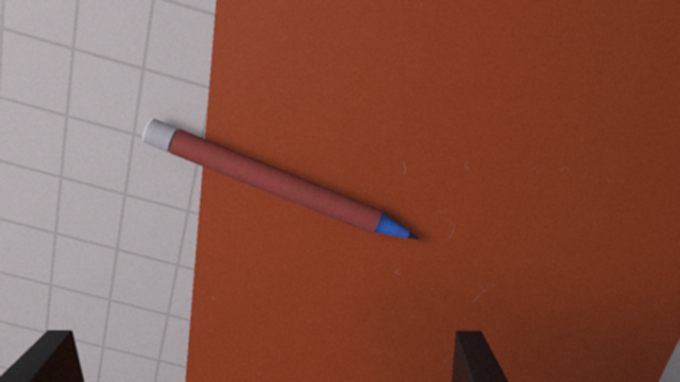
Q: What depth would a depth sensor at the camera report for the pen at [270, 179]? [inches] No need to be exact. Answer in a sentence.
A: It's roughly 8 inches from the lens.
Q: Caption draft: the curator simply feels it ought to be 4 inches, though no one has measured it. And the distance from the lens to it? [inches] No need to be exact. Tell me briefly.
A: Roughly 8 inches from the viewpoint.
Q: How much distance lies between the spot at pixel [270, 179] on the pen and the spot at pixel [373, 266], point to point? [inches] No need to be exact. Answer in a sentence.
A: The distance is about 2 inches.
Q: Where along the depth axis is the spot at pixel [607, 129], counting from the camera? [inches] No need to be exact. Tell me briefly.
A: About 8 inches from the camera.
